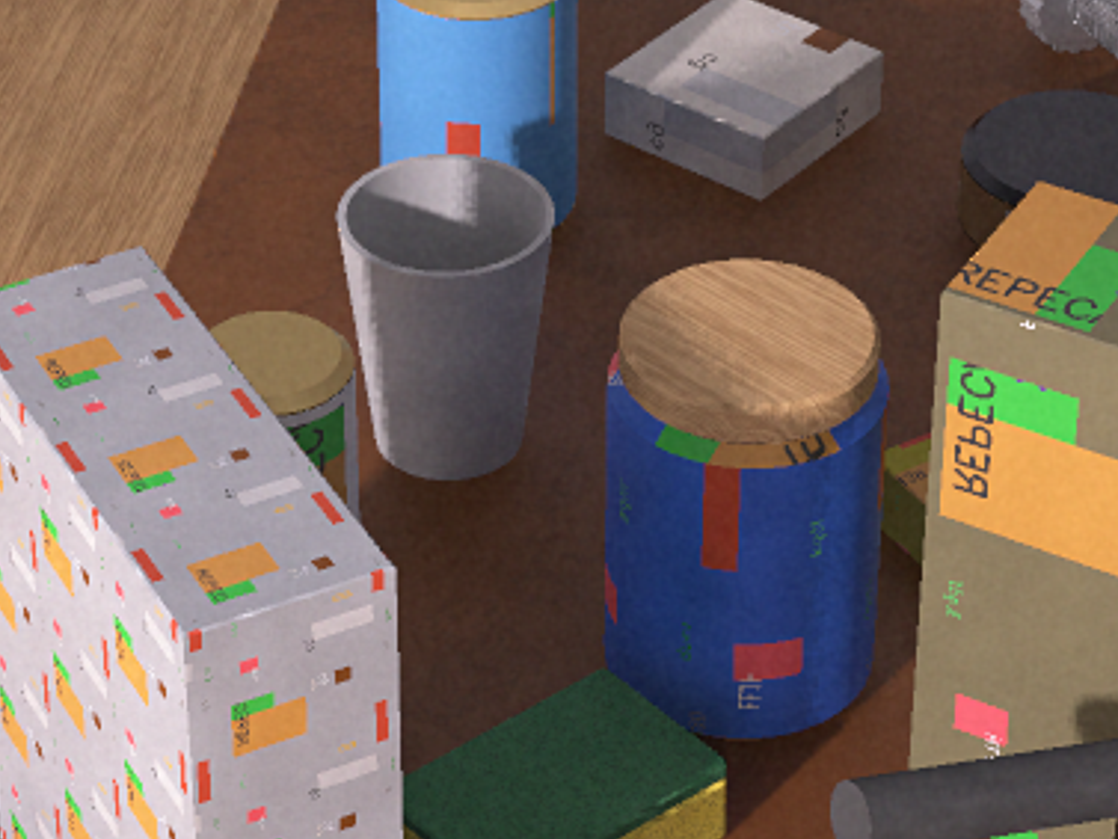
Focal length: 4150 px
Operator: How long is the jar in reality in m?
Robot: 0.15 m.
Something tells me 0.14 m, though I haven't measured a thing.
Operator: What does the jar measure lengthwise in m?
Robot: 0.15 m.
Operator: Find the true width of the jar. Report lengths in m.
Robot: 0.09 m.
